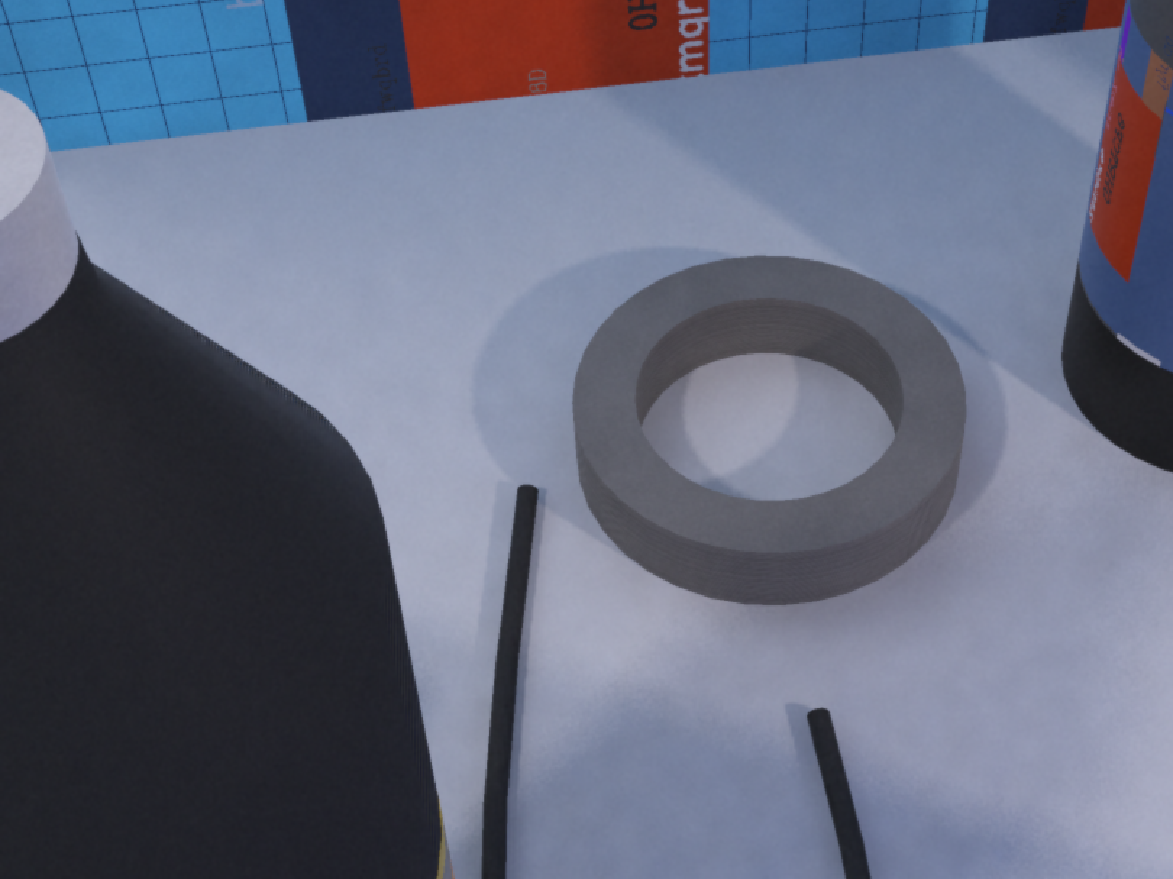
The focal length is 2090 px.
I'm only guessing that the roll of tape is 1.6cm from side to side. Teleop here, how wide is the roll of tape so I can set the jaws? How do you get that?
Depth: about 58.4 cm
Edges: (575, 430), (963, 430)
Apparent size = 963 - 575 = 388 px
Physical size = depth * apparent size / focal length = 58.4 * 388 / 2090 = 10.8 cm
